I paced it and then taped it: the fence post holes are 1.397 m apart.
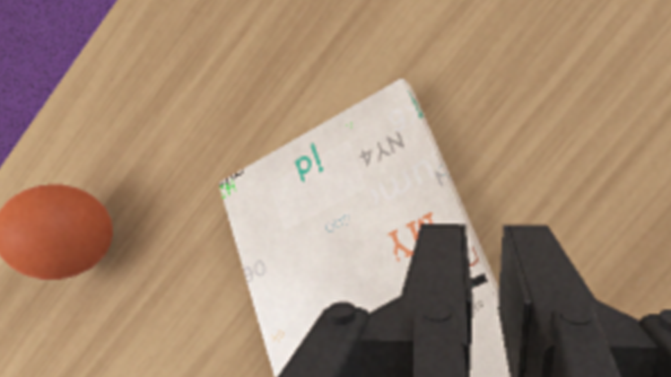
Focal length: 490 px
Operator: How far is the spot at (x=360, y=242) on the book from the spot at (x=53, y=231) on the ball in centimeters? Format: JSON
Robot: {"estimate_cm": 17.3}
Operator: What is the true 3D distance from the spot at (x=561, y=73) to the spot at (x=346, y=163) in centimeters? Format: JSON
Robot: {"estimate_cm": 11.4}
